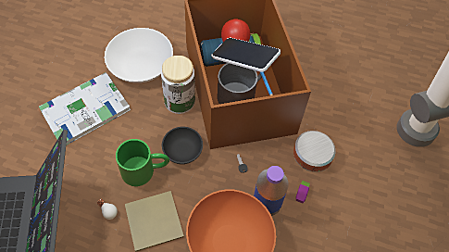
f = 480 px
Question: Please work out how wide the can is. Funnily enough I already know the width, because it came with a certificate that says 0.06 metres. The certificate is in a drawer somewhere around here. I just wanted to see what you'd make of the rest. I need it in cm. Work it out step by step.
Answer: Actual size = 6.0 cm, as given
So the width is 6.0 cm.
